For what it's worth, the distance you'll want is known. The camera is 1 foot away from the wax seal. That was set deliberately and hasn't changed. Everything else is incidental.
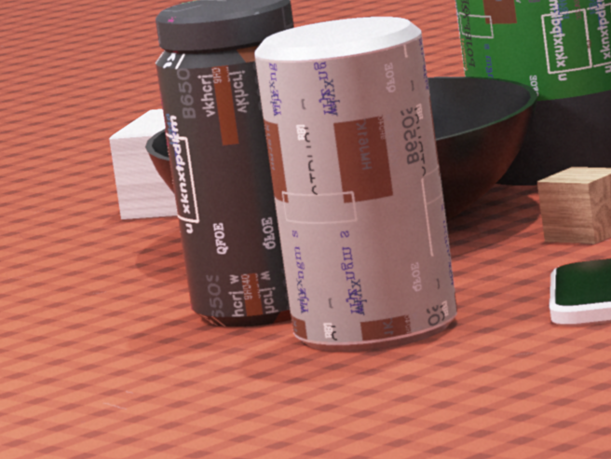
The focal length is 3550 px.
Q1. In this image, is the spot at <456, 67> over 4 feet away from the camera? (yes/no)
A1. yes

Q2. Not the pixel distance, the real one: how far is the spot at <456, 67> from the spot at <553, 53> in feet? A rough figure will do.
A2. 1 foot

